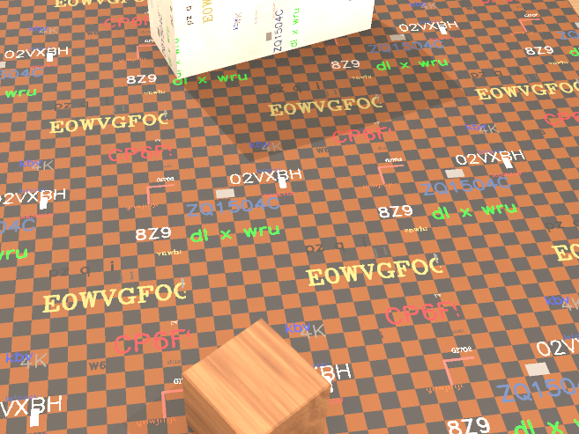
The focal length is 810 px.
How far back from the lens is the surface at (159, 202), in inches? 21.6
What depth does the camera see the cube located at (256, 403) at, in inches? 15.3
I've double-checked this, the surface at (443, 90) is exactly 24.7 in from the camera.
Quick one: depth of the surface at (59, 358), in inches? 17.7
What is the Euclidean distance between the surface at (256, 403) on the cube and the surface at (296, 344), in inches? 3.5
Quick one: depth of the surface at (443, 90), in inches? 24.7
